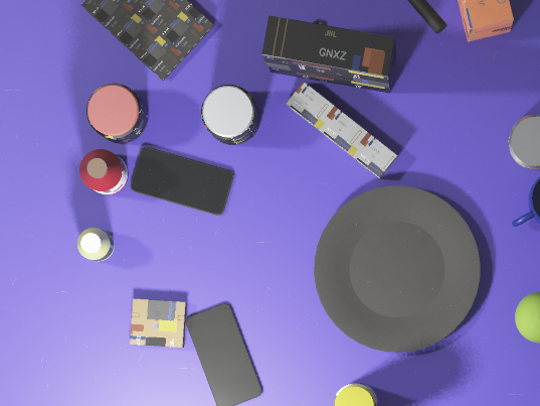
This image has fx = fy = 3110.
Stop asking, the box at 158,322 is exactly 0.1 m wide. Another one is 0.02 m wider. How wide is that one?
0.12 m

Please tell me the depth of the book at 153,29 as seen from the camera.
around 5.97 m

